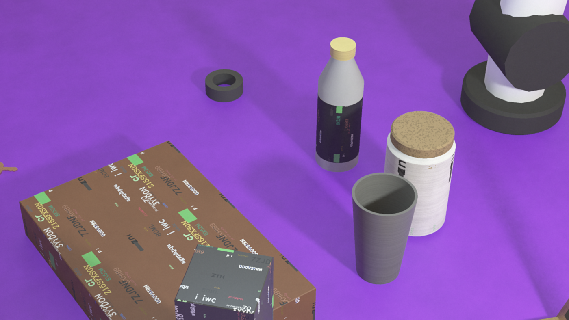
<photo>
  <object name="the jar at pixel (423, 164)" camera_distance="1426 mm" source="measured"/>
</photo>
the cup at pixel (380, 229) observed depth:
1368 mm
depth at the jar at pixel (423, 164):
1426 mm
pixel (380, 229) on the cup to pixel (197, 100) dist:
517 mm
